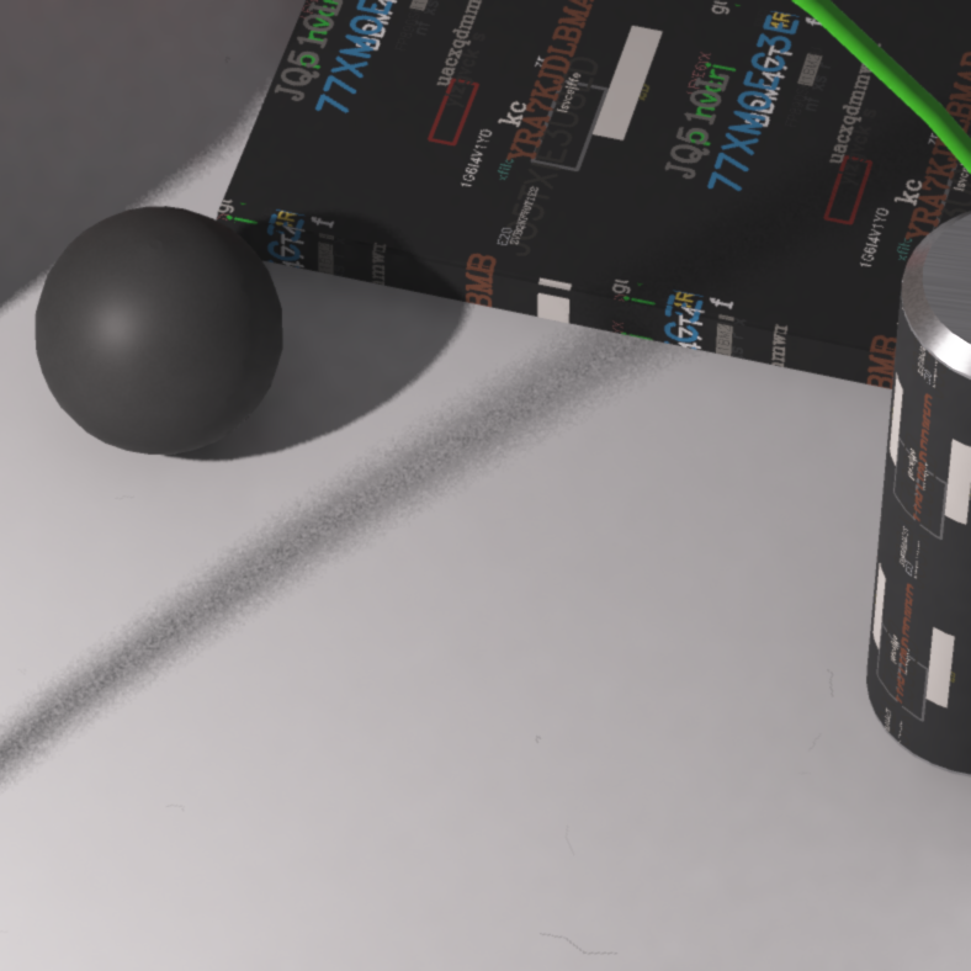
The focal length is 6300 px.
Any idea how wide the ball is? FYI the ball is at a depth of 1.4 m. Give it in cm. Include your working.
Depth = 140.0 cm (your figure)
Endpoints: (35, 330), (281, 330)
Size in pixels = 281 - 35 = 246 px
Actual size = depth * size in pixels / focal length = 140.0 * 246 / 6300 = 5.5 cm
